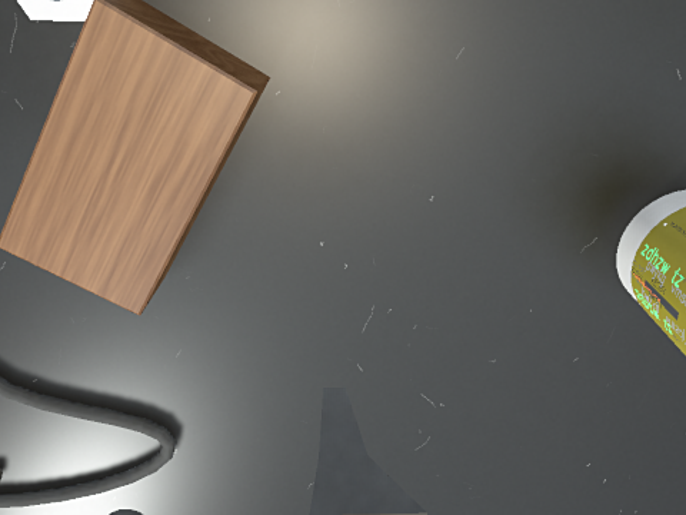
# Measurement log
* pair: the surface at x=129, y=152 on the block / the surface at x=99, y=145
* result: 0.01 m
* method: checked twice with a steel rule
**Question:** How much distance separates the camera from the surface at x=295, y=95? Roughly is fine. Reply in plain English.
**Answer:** The depth is 0.24 m.

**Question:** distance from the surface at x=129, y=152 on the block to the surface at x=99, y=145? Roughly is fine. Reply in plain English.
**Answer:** I get 0.01 m.

